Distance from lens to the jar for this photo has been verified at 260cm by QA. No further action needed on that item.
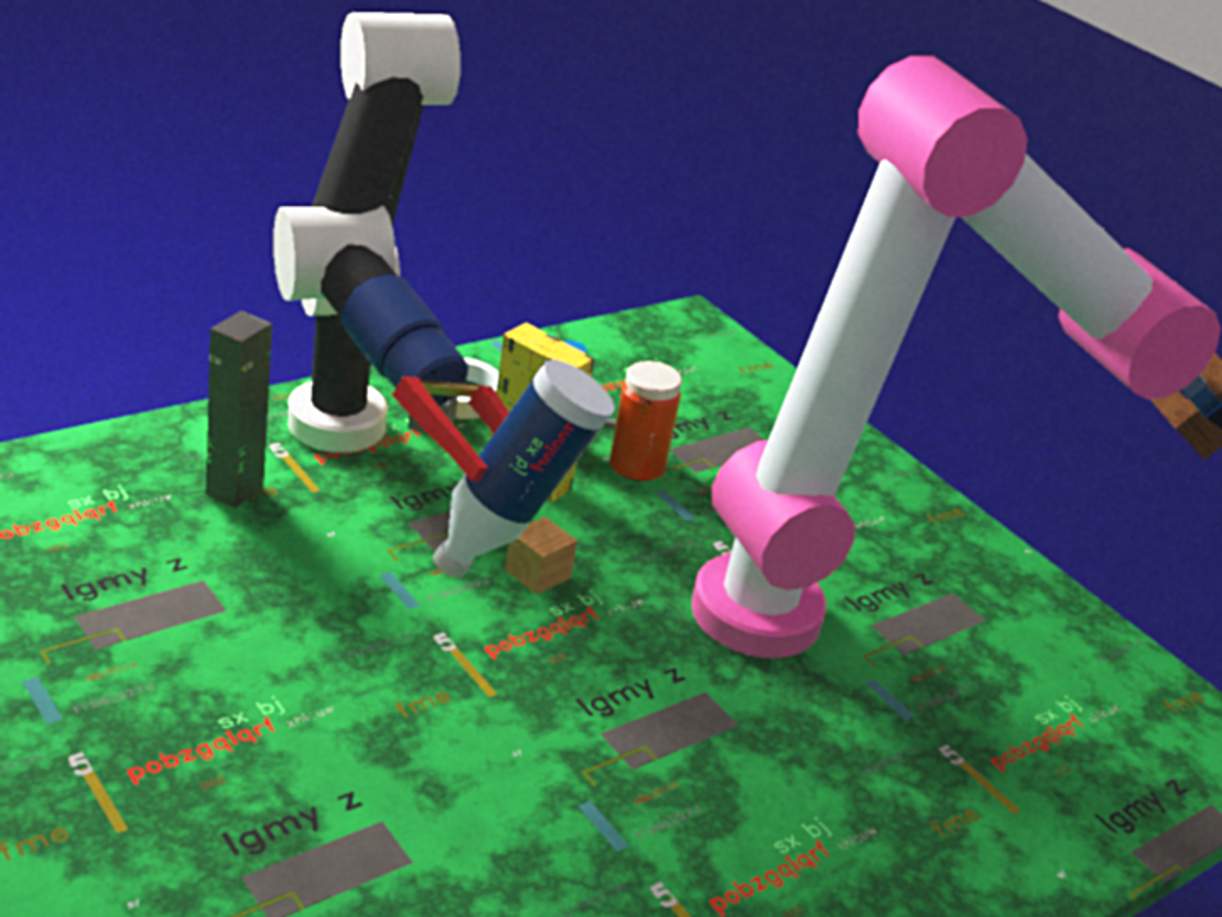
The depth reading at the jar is 260cm.
